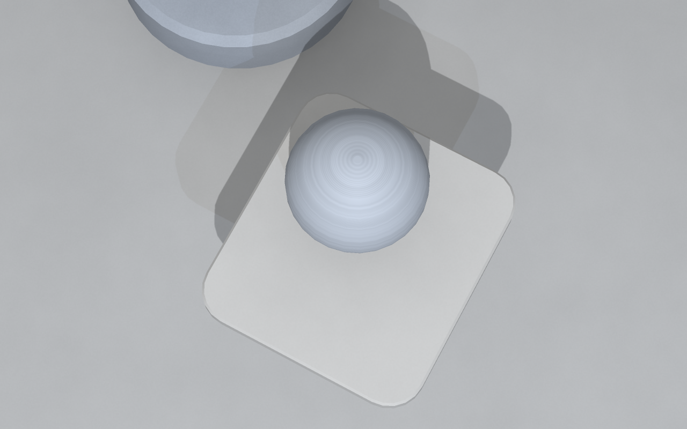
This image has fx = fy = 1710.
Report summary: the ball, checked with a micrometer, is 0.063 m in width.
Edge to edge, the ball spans 0.063 m.
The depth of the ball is 0.731 m.
